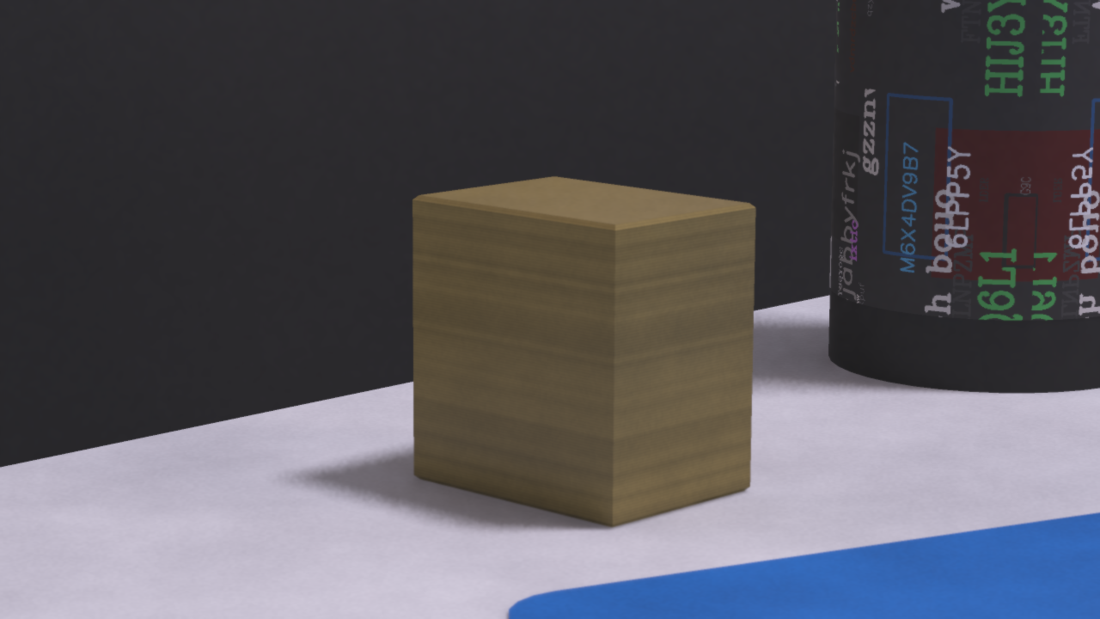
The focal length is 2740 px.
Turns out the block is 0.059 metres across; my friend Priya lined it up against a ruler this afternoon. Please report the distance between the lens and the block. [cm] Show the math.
Real size = 5.9 cm, as given
Edges: (413, 348), (751, 355)
Size in pixels = sqrt((751 - 413)**2 + (355 - 348)**2) = 338 px
Depth = focal length * real size / size in pixels = 2740 * 5.9 / 338 = 47.8 cm
